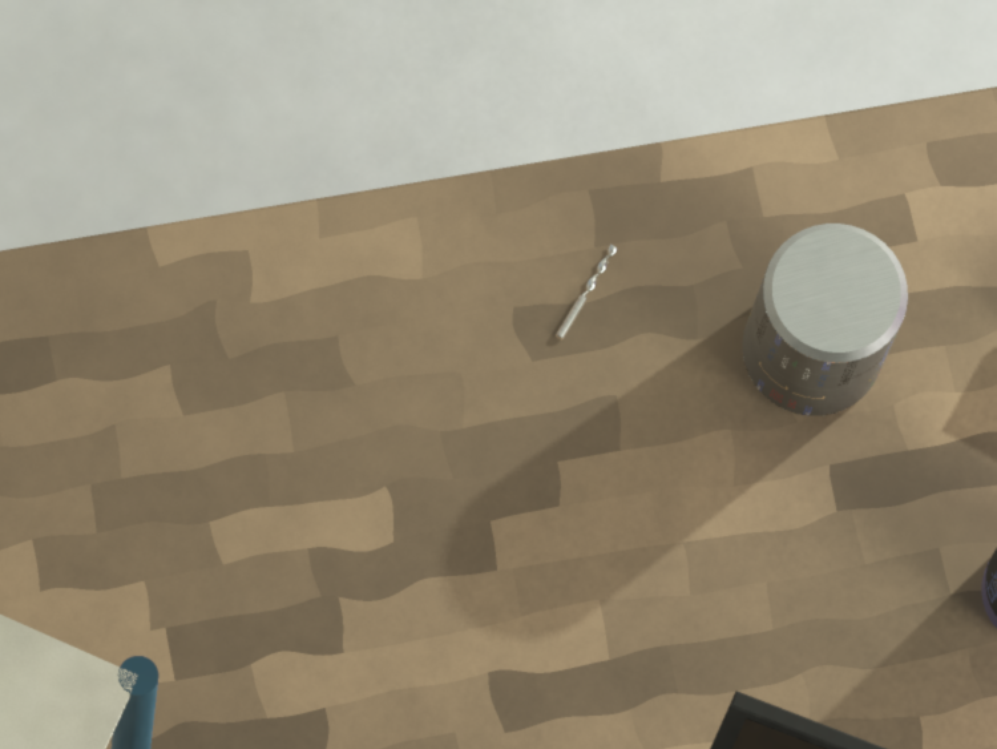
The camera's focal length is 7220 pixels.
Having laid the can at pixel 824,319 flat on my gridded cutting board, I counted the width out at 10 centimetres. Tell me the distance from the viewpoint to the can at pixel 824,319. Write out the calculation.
Actual size ≈ 10.0 cm (from the question)
Opposite edges: (758, 295), (891, 345)
Size in pixels = √((891 − 758)² + (345 − 295)²) = 142 px
Depth = focal length × actual size / size in pixels = 7220 × 10.0 / 142 = 508.5 cm
